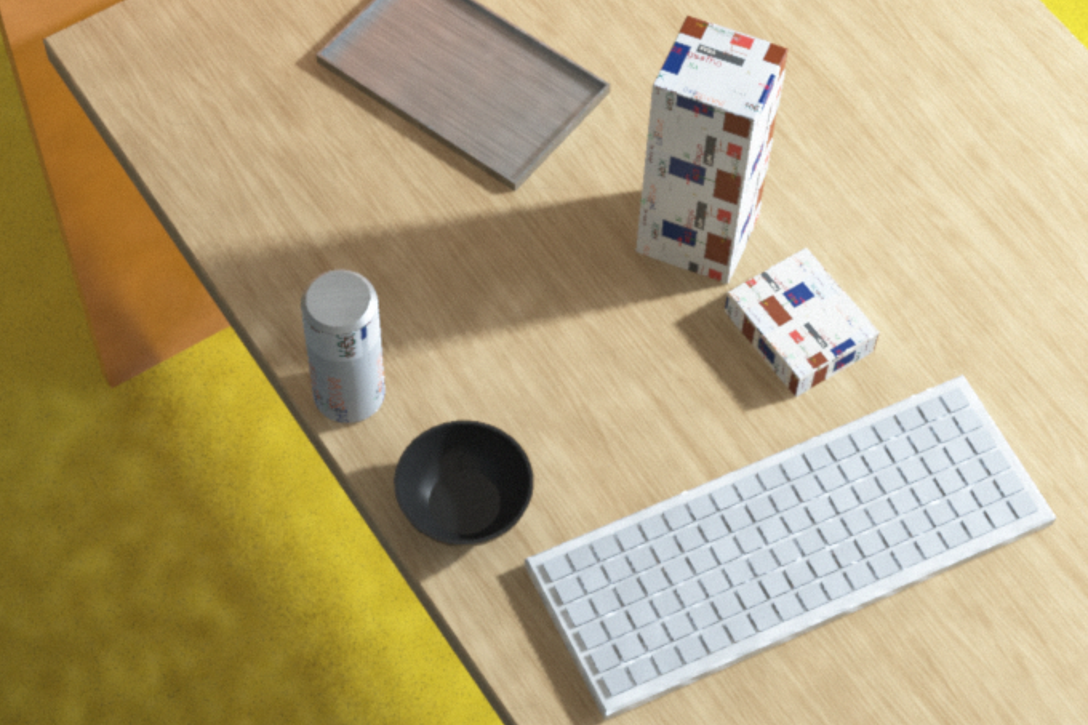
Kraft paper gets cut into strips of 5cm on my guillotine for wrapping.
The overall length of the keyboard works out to 36cm.
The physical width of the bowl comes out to 10cm.
